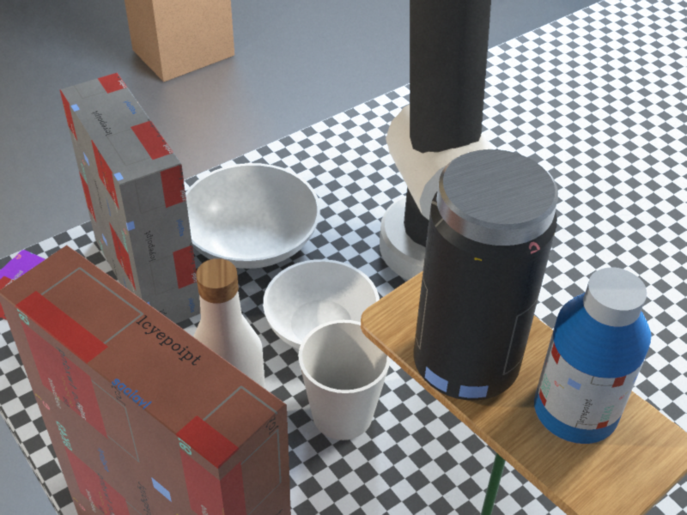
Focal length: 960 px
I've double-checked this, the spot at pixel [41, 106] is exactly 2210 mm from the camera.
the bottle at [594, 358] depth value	502 mm
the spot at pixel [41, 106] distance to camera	2210 mm
